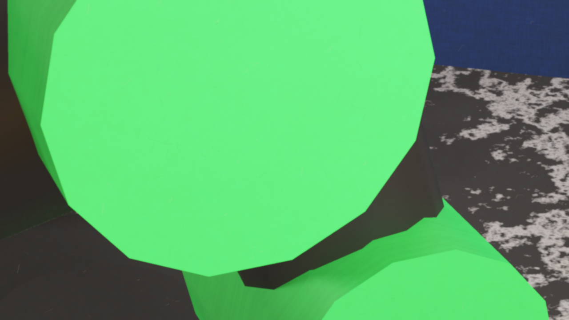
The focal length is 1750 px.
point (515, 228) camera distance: 1044 mm
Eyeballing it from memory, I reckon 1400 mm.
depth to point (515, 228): 1044 mm
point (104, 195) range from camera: 431 mm
